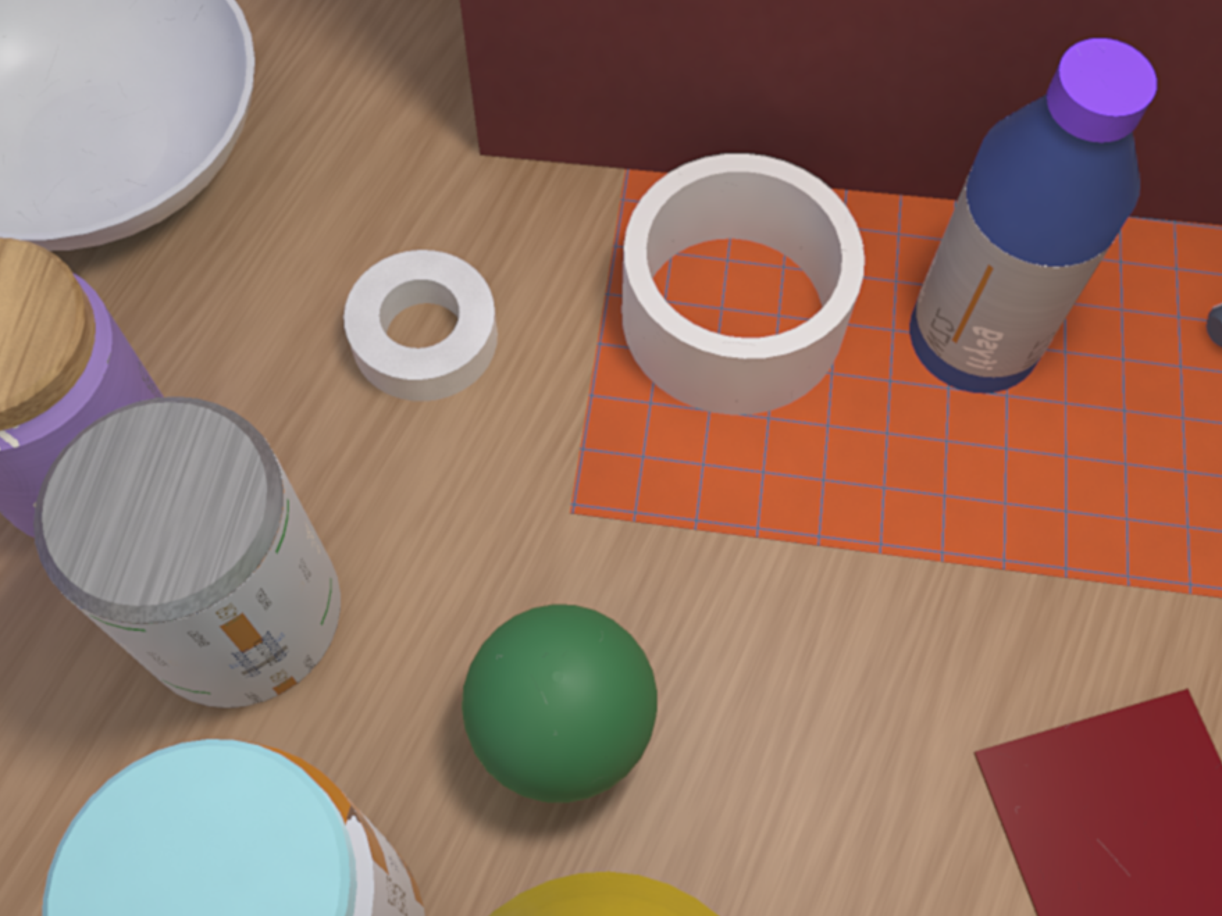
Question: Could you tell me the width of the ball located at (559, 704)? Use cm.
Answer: 6.4 cm

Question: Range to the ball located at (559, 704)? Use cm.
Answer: 43.1 cm

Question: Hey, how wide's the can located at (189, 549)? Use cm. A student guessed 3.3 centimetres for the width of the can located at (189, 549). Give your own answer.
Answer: 7 cm

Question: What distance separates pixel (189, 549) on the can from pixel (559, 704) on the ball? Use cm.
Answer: 12.3 cm

